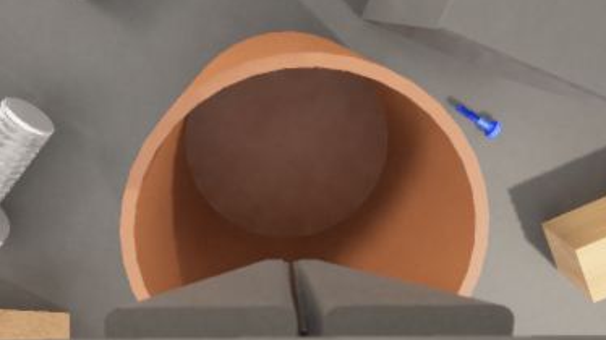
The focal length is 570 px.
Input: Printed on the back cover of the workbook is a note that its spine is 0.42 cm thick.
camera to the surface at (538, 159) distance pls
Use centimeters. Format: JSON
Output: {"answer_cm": 23.2}
